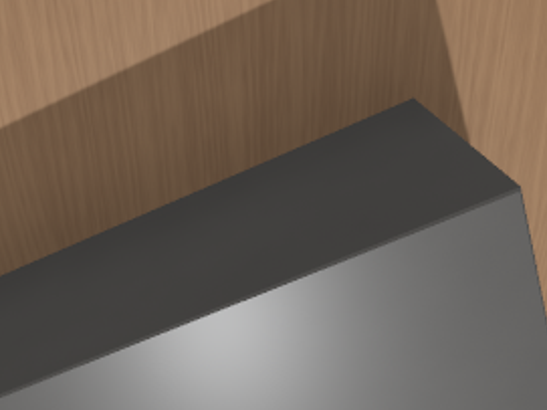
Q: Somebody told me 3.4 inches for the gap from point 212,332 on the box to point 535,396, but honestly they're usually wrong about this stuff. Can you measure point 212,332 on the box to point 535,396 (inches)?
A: 4.3
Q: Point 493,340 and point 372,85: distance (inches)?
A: 3.9
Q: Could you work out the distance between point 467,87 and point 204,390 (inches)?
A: 5.8
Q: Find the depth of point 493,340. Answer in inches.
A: 8.8
